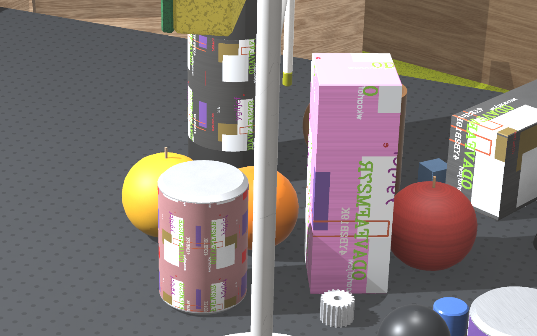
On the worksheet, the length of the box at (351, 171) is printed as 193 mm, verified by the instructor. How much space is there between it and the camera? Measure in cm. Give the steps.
Physical size = 19.3 cm (your figure)
Endpoints: (348, 291), (357, 53)
Apparent size = sqrt((357 - 348)^2 + (291 - 53)^2) = 238 px
Focal length: about 1290 px
Distance = focal length * physical size / apparent size = 1290 * 19.3 / 238 = 104.6 cm
